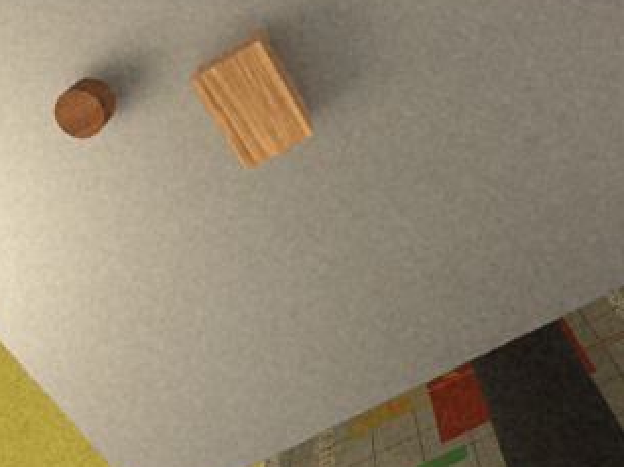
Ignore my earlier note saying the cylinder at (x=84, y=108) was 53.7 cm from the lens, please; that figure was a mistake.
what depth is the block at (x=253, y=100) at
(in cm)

Close to 36.8 cm.

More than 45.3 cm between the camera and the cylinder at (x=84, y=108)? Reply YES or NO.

NO

